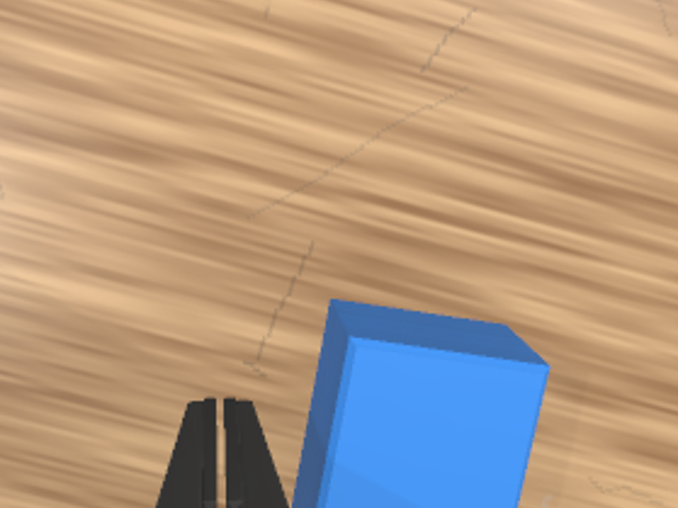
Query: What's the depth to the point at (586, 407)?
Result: around 15.4 cm
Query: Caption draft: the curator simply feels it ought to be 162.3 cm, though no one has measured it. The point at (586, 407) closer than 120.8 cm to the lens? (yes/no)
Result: yes
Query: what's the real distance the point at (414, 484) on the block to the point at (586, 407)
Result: around 3.9 cm
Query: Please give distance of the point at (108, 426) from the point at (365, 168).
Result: around 5.7 cm
